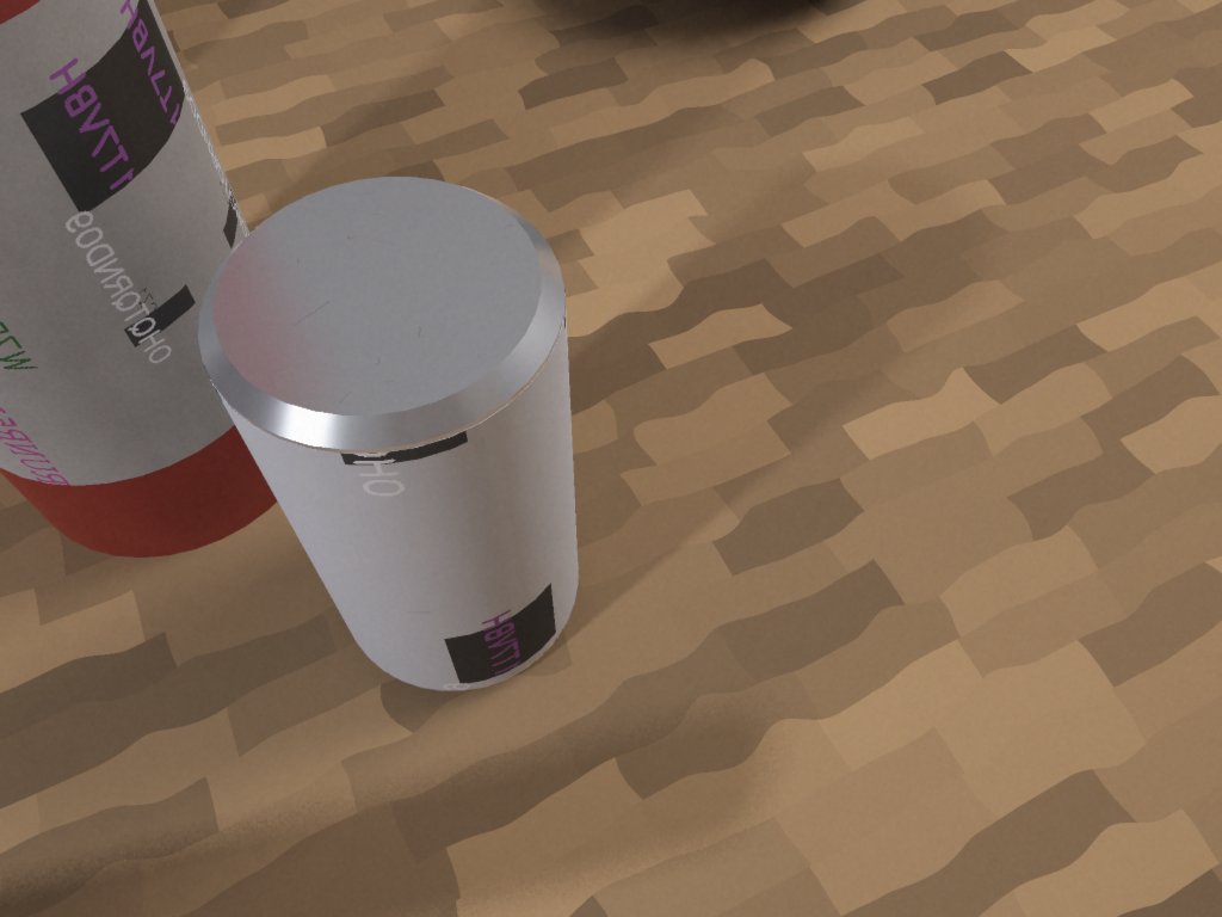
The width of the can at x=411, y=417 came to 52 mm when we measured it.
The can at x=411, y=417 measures 52 mm across.
